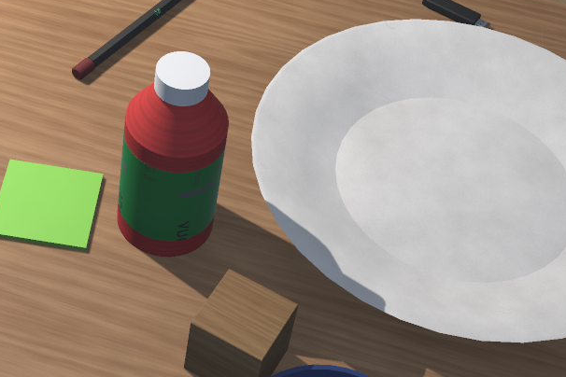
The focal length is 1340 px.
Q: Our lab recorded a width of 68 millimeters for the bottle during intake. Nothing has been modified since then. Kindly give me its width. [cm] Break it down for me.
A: True size = 6.8 cm (from the question)
Answer: 6.8 cm
